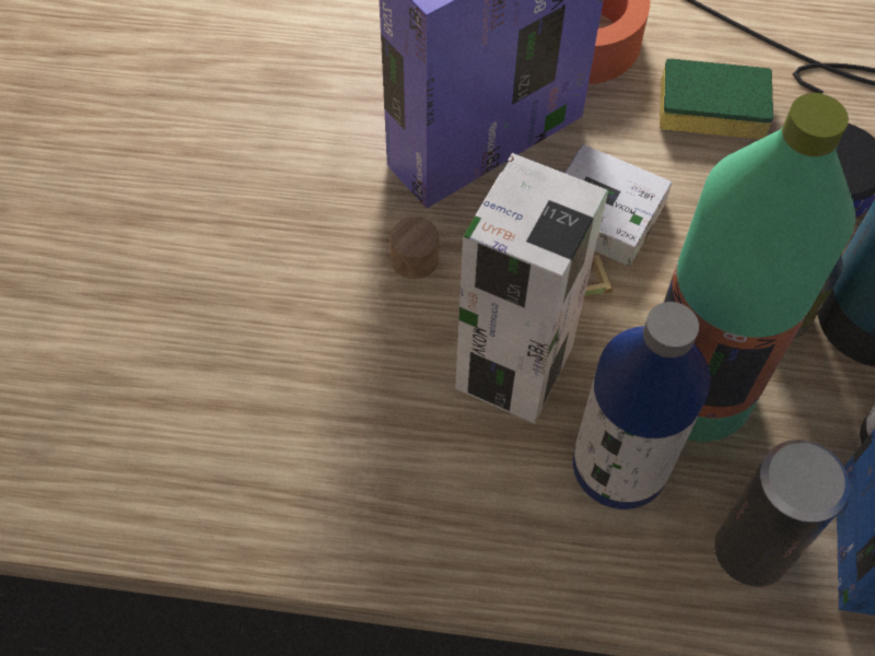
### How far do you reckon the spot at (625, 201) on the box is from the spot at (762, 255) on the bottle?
286 mm

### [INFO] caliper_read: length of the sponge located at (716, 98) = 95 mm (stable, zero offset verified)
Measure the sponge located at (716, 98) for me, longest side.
According to the information above, 95 mm.

